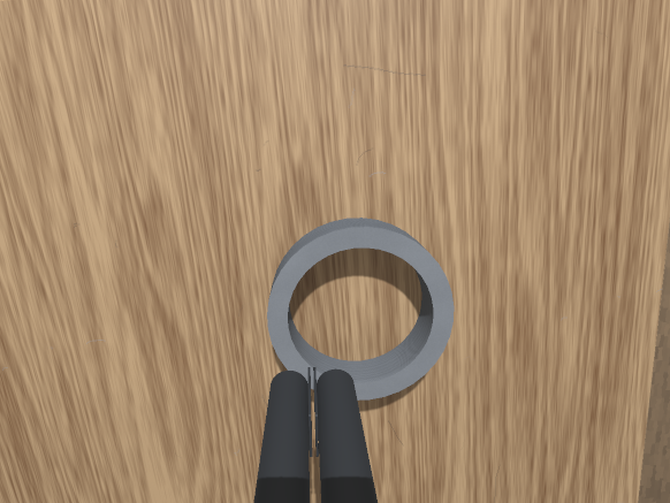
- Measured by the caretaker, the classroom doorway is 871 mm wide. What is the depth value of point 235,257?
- 245 mm.
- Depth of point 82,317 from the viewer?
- The depth is 248 mm.
